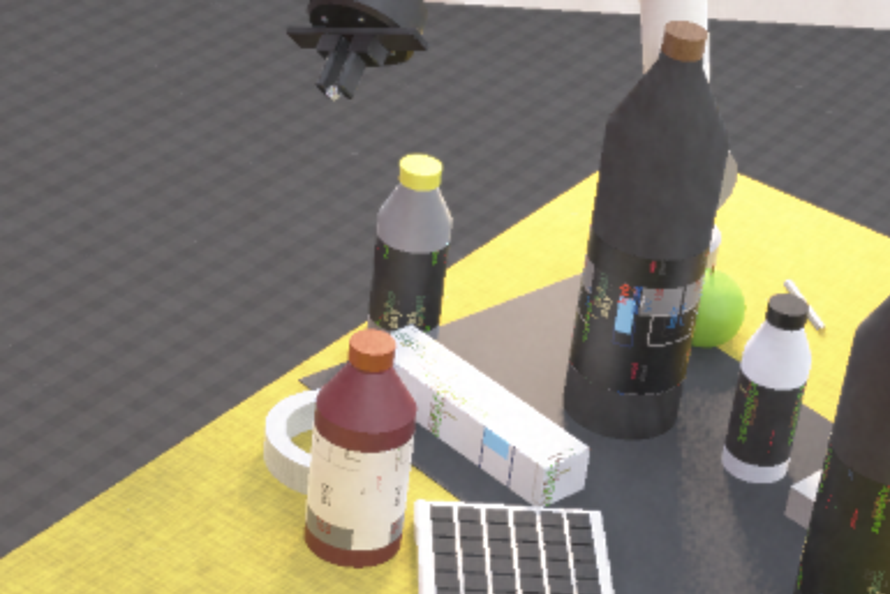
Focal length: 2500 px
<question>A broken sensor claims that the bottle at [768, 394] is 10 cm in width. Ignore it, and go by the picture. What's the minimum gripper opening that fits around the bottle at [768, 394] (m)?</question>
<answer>0.05 m</answer>
